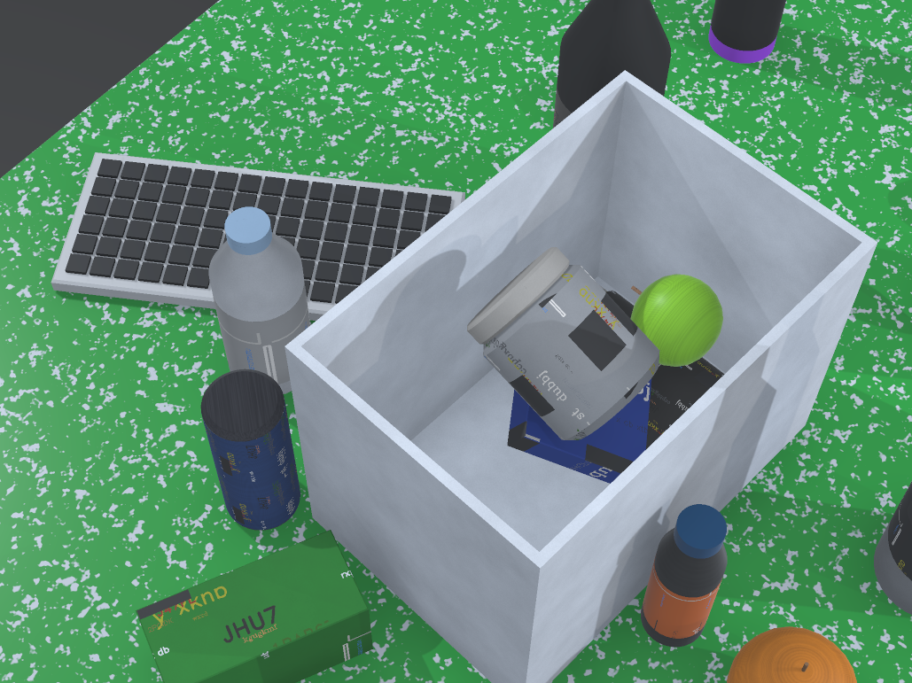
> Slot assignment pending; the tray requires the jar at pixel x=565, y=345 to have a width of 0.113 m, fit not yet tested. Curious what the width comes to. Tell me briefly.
For the jar at pixel x=565, y=345, the width is 0.1 m.
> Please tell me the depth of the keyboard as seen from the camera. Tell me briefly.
The camera depth at the keyboard is 1.199 m.
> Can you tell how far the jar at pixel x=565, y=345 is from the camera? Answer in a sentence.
The camera depth at the jar at pixel x=565, y=345 is 0.901 m.
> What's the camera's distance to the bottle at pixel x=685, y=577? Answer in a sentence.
The distance from the camera to the bottle at pixel x=685, y=577 is 0.934 m.
